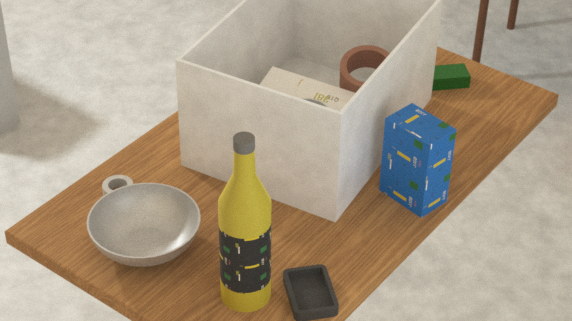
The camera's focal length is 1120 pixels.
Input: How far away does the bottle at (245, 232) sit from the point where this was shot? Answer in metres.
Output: About 1.58 metres
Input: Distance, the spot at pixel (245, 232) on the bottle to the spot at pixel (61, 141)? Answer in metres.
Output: About 2.03 metres
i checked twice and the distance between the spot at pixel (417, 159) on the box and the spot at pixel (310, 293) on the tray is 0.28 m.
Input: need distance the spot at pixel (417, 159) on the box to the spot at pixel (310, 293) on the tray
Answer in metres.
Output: 0.28 metres
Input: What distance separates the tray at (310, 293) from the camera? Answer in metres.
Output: About 1.71 metres
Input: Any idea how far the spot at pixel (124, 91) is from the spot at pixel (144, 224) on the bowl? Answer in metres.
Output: About 1.94 metres
